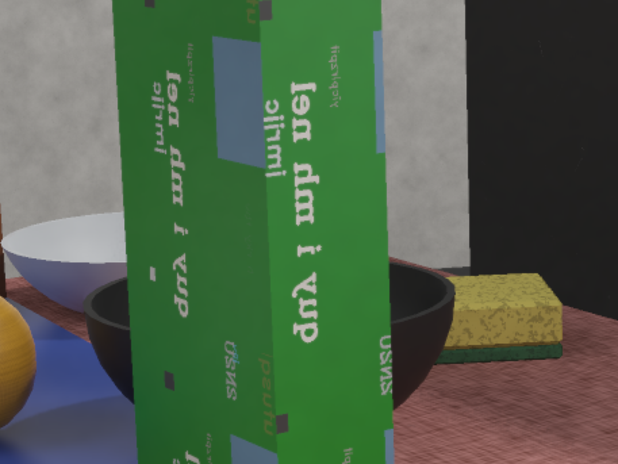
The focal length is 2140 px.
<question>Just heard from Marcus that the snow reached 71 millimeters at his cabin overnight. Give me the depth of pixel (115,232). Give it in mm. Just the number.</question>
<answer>1060</answer>
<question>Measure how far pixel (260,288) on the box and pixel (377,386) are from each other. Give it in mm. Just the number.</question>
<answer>47</answer>
